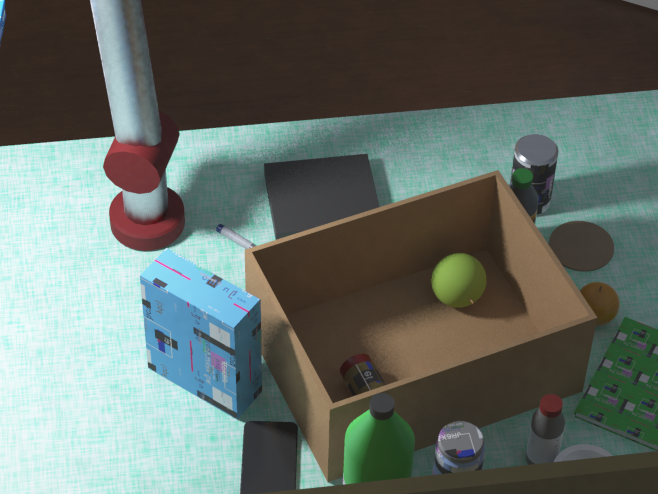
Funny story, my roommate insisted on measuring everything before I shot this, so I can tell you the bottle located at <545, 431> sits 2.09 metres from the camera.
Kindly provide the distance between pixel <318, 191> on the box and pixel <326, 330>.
I get 0.21 metres.
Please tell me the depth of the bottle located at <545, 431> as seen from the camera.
Depth: 2.09 metres.
